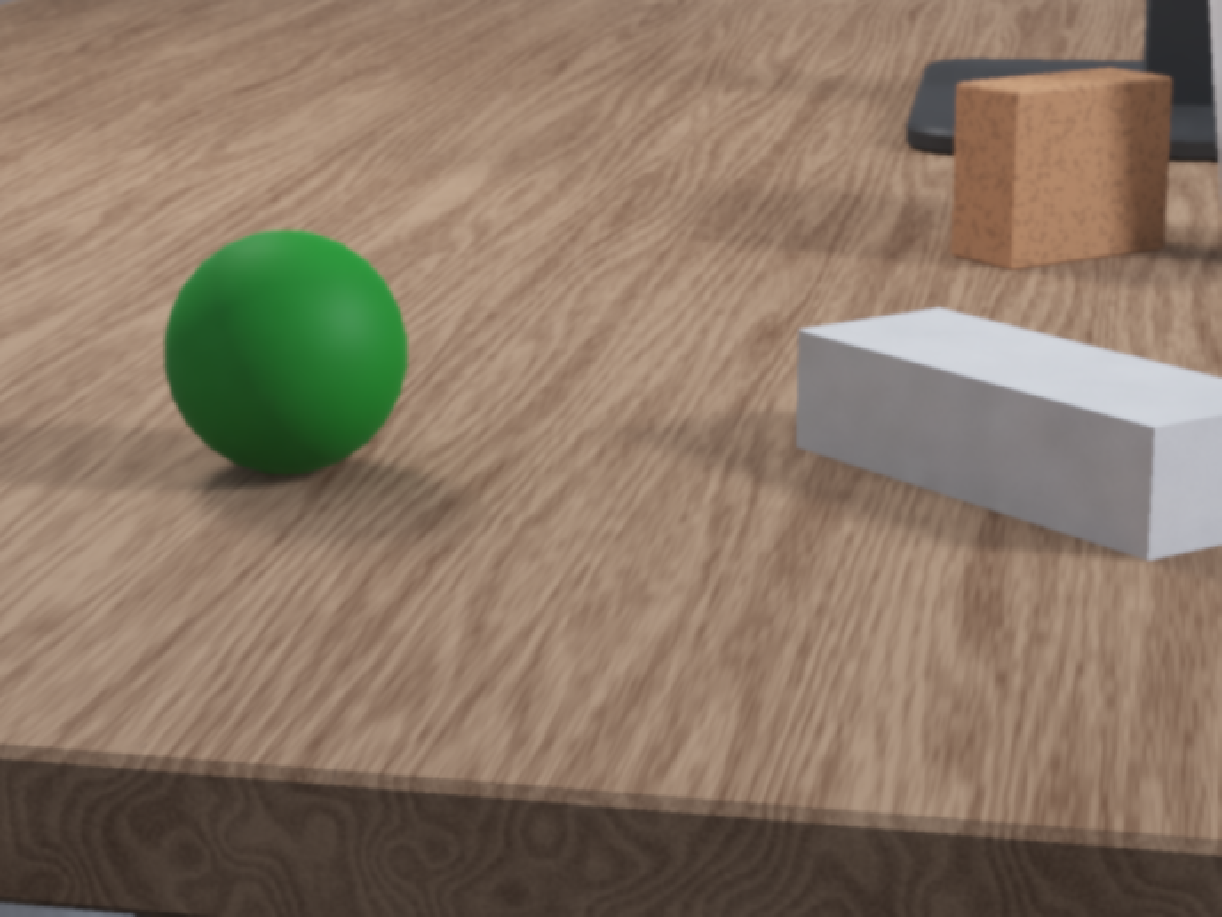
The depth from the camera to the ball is 69.7 cm.
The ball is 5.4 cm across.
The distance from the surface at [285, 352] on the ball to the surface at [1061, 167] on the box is 34.7 cm.
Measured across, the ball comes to 5.4 cm.
